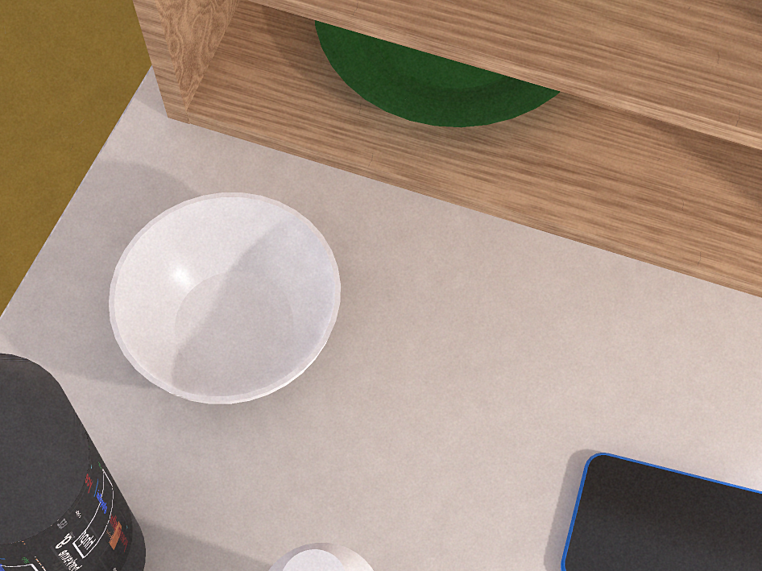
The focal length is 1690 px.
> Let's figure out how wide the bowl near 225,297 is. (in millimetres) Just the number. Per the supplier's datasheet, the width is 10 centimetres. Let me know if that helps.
100
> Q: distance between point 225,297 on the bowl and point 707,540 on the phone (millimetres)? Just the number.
245
